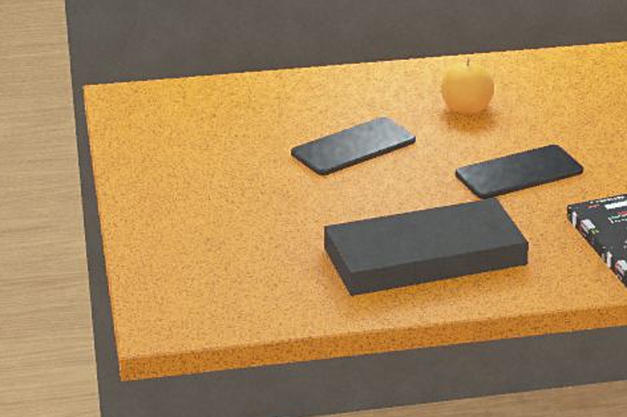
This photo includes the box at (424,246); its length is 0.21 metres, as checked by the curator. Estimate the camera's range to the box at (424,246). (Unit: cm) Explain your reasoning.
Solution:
Physical size ≈ 21.0 cm (your figure)
Edge pixels: (332, 262), (518, 231)
Size in the image = √((518 - 332)² + (262 - 231)²) = 189 px
Focal length ≈ 1970 px
Distance = focal length × physical size / size in the image = 1970 × 21.0 / 189 = 218.9 cm
